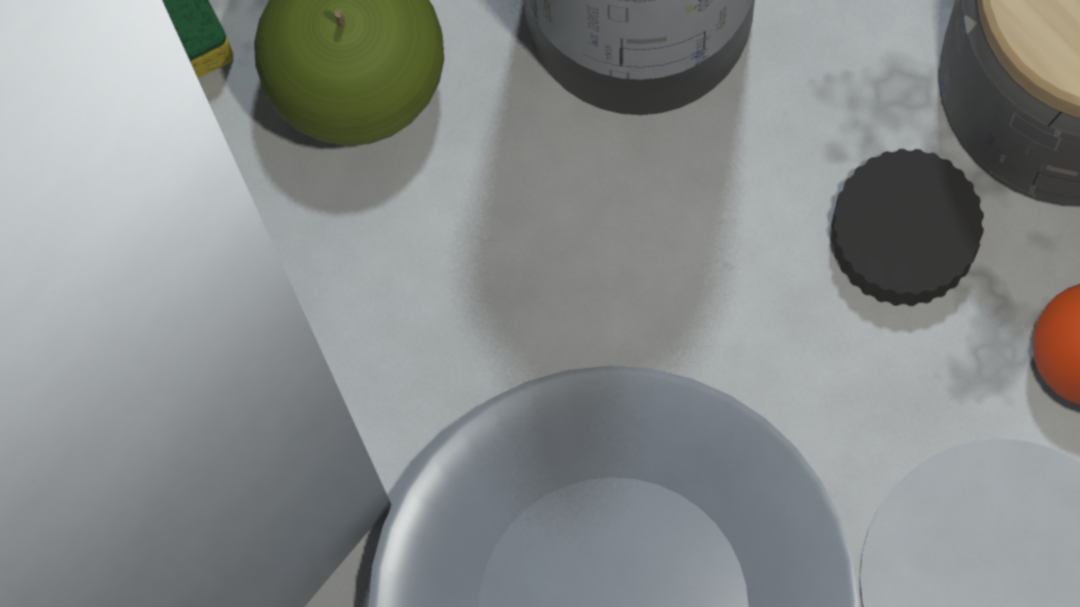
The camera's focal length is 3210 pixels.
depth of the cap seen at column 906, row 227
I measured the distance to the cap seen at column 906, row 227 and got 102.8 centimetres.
102.8 centimetres, as you mentioned.
